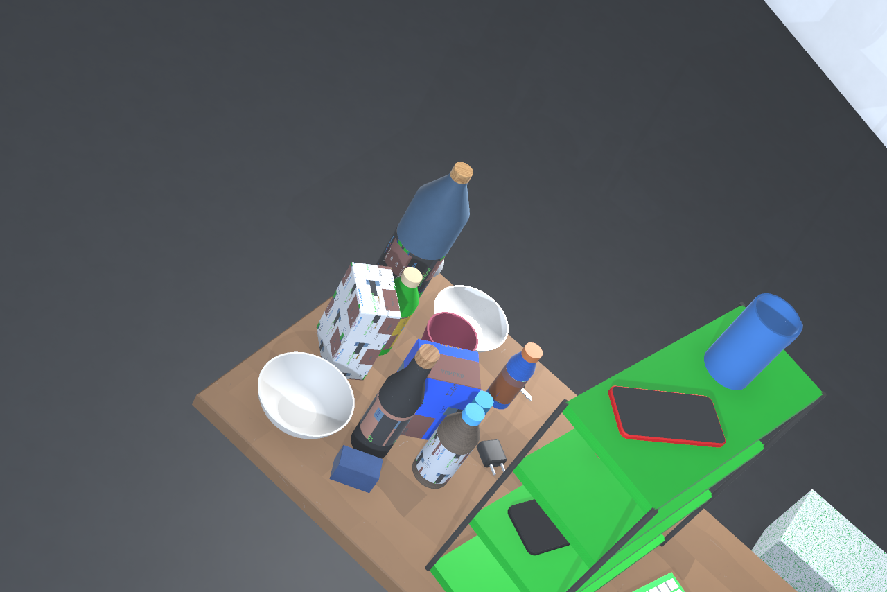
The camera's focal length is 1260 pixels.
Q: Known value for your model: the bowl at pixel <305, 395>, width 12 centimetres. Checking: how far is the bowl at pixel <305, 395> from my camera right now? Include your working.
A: Real size = 12.0 cm (your figure)
Opposite edges: (258, 395), (353, 395)
Apparent size = 353 - 258 = 95 px
Distance = focal length * real size / apparent size = 1260 * 12.0 / 95 = 159.2 cm
